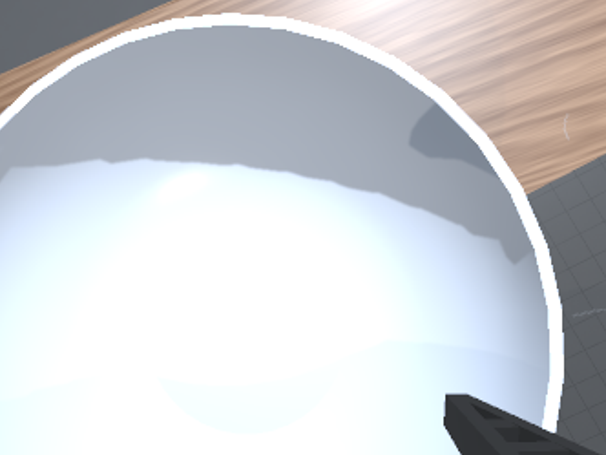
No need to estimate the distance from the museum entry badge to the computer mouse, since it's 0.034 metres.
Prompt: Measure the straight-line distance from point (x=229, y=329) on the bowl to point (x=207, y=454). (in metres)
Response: 0.043 metres

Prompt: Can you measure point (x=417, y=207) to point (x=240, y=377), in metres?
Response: 0.082 metres

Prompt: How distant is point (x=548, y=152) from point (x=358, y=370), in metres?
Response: 0.094 metres

